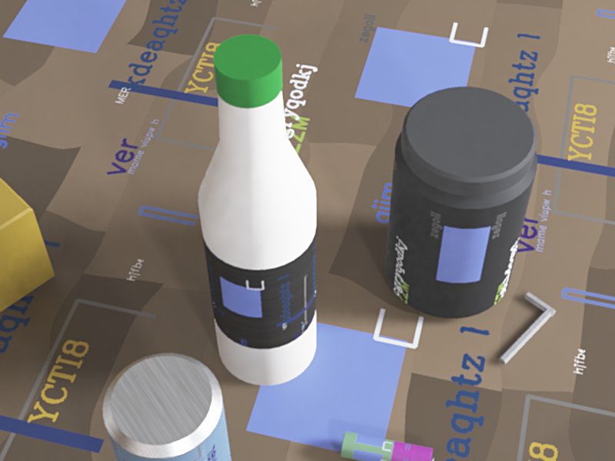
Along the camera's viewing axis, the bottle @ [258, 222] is 19.7 inches out.
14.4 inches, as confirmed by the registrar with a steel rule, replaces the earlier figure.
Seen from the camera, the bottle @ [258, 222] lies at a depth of 14.4 inches.
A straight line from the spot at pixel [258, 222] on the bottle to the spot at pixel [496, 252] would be 4.7 inches long.
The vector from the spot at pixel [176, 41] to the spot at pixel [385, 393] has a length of 10.1 inches.
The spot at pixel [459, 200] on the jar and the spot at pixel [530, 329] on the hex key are 3.5 inches apart.
